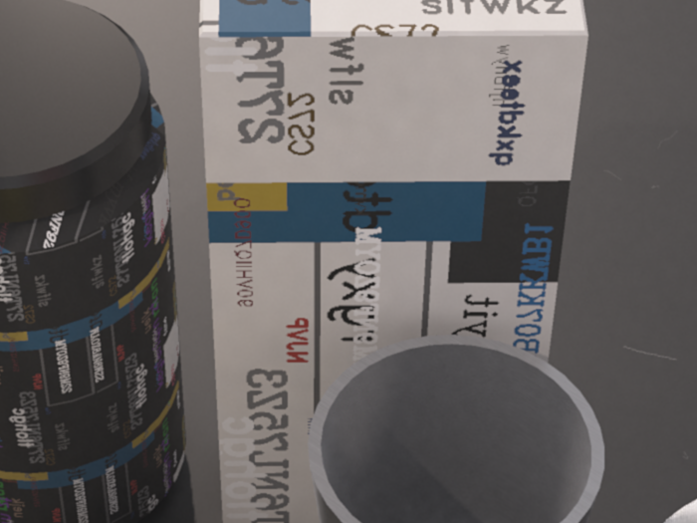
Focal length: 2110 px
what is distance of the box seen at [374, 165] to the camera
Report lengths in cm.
Somewhere near 48.2 cm.
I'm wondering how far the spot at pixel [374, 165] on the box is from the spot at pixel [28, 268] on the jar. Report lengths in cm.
Close to 8.7 cm.
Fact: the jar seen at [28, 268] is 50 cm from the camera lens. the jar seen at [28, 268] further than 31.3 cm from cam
yes
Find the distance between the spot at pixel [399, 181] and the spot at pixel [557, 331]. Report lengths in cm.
17.5 cm
